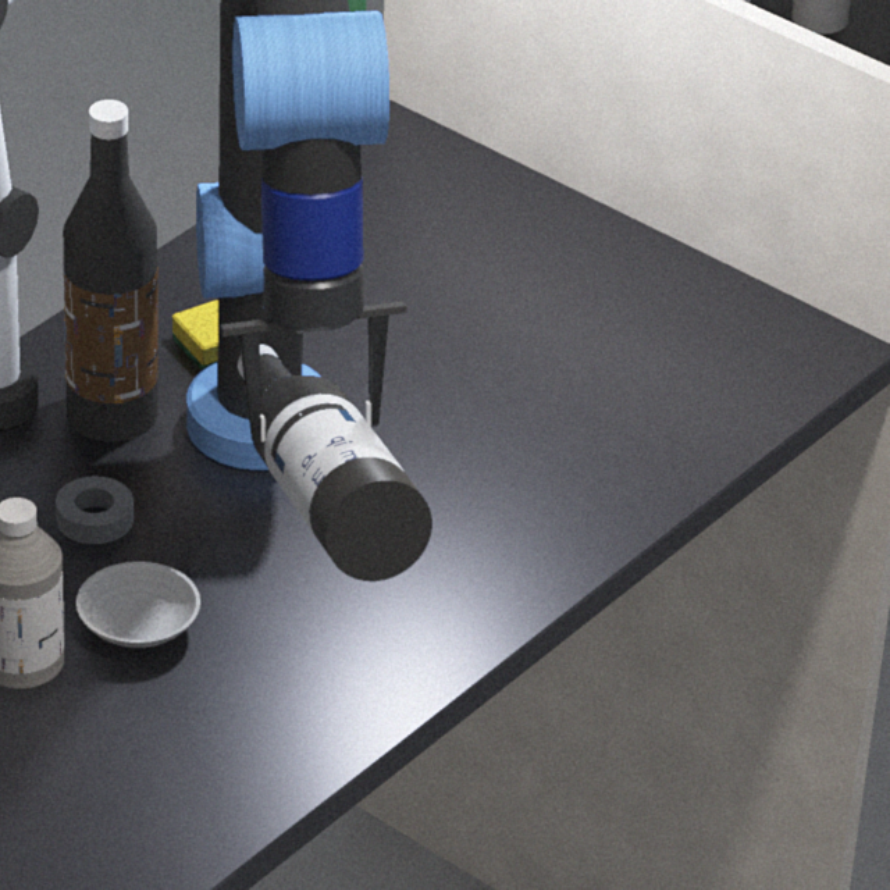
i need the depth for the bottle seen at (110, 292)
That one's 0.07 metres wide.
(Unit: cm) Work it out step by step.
True size ≈ 7.0 cm (from the question)
Edges: (64, 271), (156, 270)
Apparent size = sqrt((156 - 64)^2 + (271 - 270)^2) = 92 px
Focal length ≈ 4140 px
Distance = focal length * true size / apparent size = 4140 * 7.0 / 92 = 315.0 cm
